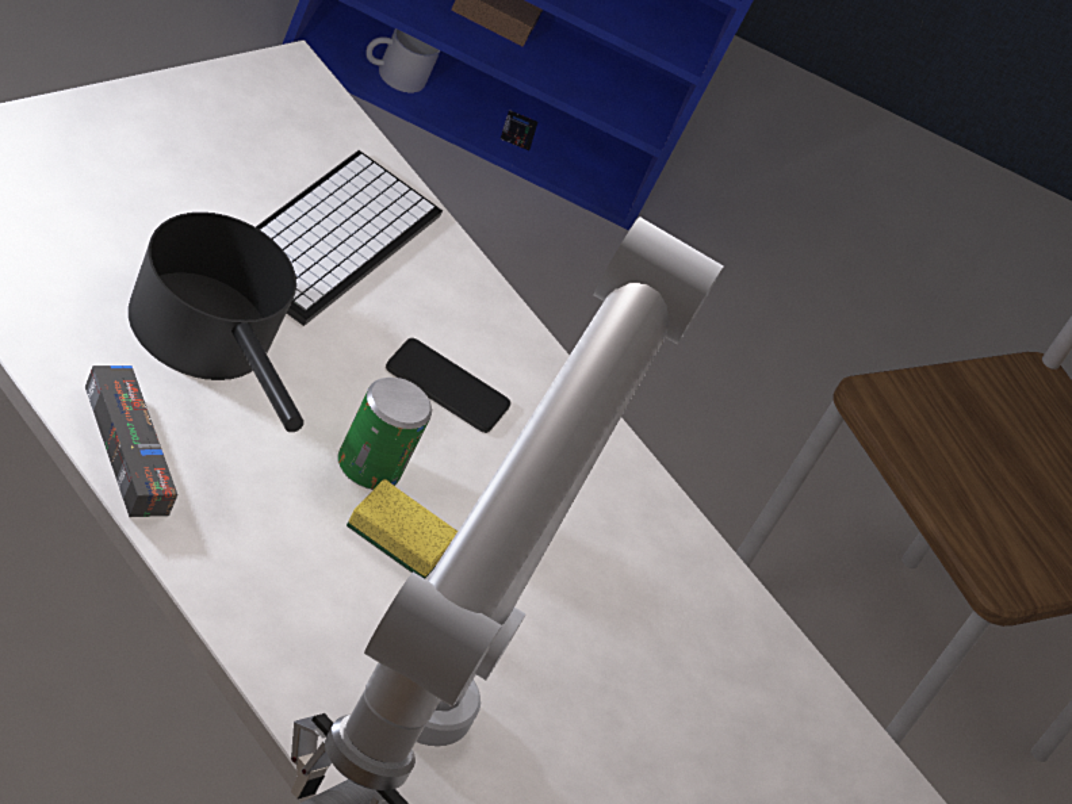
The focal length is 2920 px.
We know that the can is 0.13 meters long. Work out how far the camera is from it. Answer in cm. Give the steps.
Physical span ≈ 13.0 cm (as stated)
Edges: (358, 485), (409, 382)
Apparent span = √((409 - 358)² + (485 - 382)²) = 115 px
Distance = focal length × physical span / apparent span = 2920 × 13.0 / 115 = 330.1 cm
